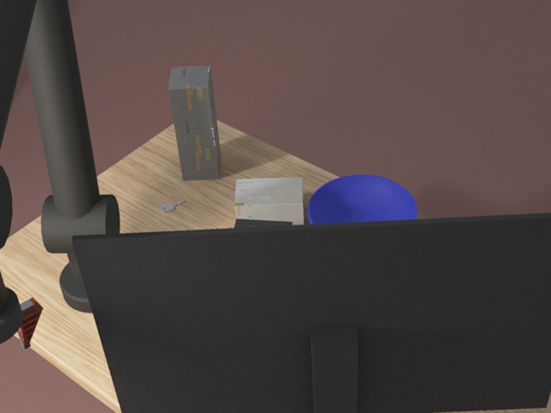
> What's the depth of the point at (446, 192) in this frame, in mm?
Around 2604 mm
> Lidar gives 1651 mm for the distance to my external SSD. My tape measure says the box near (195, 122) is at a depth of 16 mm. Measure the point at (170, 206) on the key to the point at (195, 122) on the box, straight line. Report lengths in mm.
Around 169 mm
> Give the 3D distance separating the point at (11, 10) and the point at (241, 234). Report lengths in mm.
Around 397 mm
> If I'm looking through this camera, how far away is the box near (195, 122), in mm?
It looks closer to 1611 mm, so I'd double-check that 16 mm.
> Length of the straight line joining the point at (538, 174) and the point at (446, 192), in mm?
Around 296 mm
